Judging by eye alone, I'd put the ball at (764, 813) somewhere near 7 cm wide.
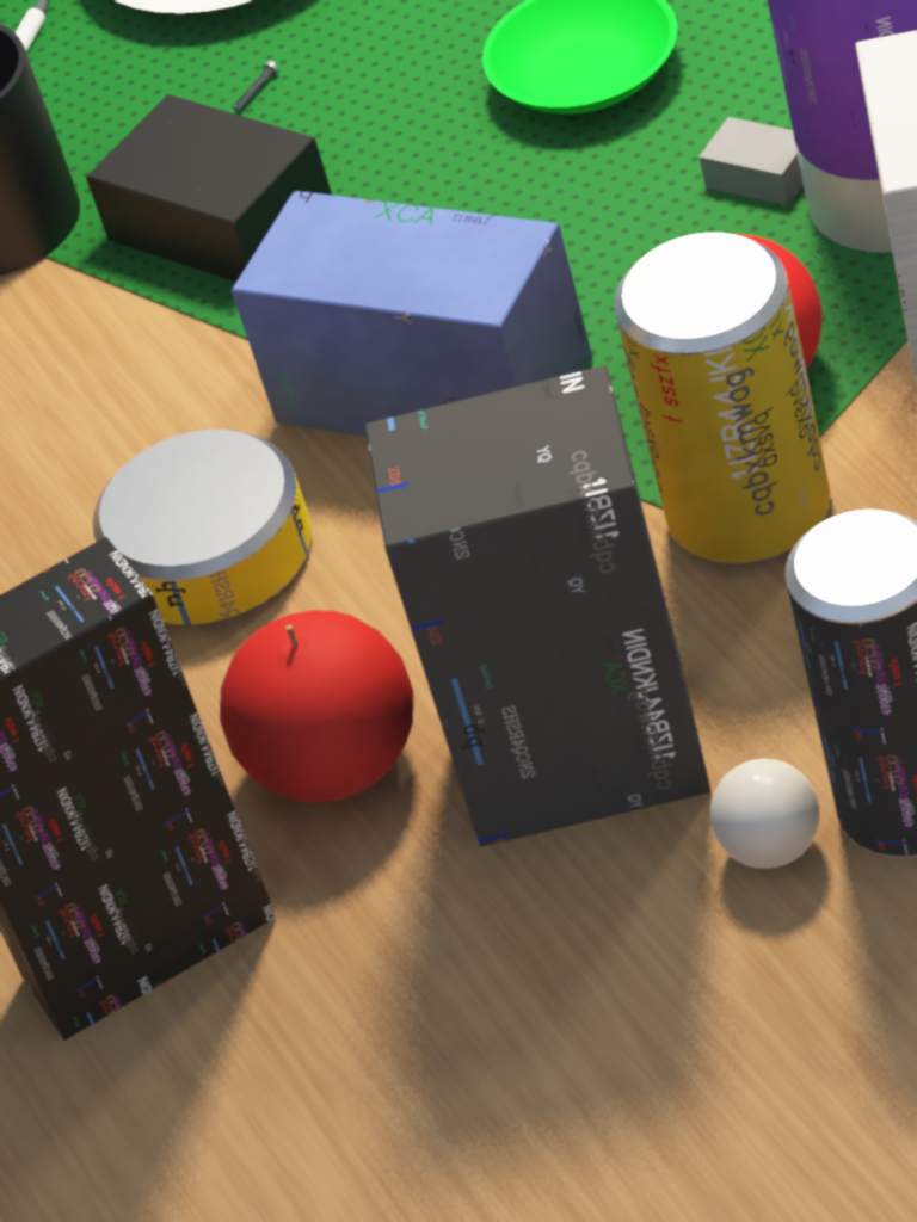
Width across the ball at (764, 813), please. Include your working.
Distance from the camera ≈ 144.2 cm
Edge pixels: (711, 813), (819, 813)
Apparent size = 819 − 711 = 108 px
Focal length ≈ 3990 px
Actual size = distance from the camera × apparent size ÷ focal length = 144.2 × 108 ÷ 3990 = 3.9 cm
